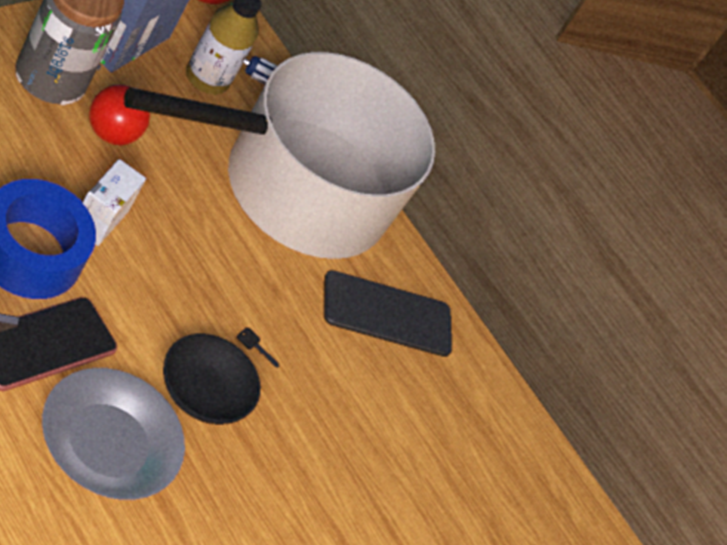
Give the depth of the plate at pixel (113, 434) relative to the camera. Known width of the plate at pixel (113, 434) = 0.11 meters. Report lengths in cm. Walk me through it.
True size = 11.0 cm (given)
Edge pixels: (46, 400), (179, 467)
Size in the image = sqrt((179 - 46)^2 + (467 - 400)^2) = 149 px
Focal length: about 1990 px
Distance = focal length * true size / size in the image = 1990 * 11.0 / 149 = 146.9 cm
